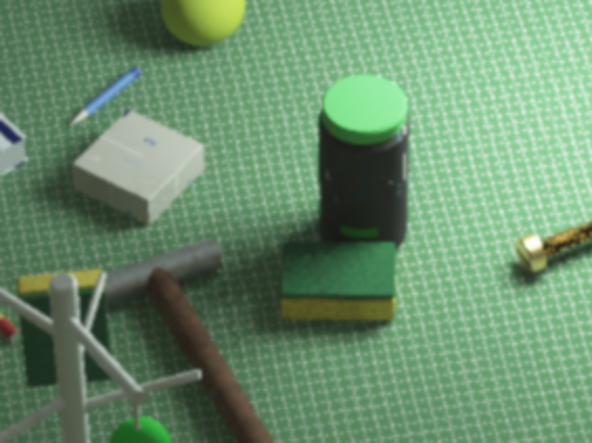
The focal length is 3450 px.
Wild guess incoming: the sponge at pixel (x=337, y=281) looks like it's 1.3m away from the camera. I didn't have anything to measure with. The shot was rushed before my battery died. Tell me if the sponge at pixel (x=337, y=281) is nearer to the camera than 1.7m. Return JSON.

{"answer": false}

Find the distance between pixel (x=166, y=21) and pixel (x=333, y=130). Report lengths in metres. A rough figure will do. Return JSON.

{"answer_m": 0.3}

